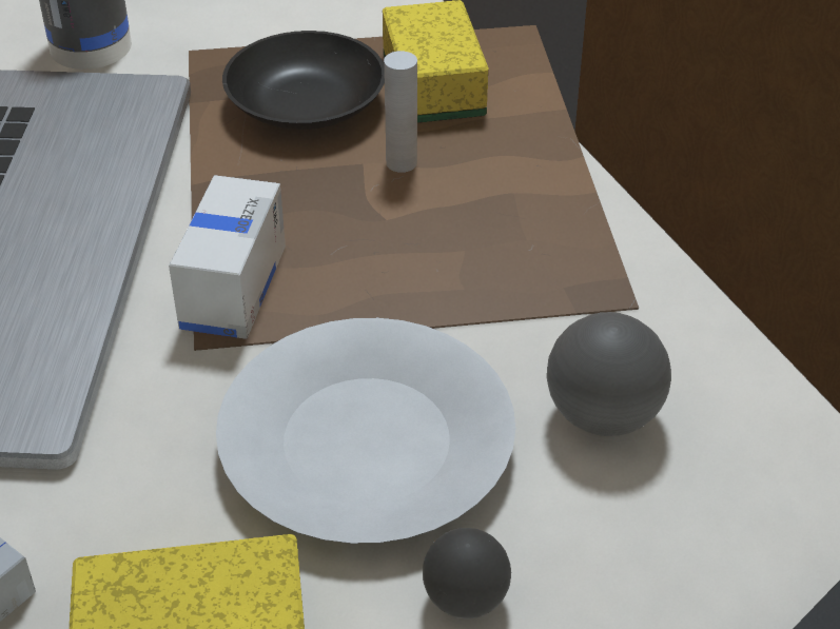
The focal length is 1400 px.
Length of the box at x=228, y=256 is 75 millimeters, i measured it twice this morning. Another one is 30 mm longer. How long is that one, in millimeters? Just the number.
105
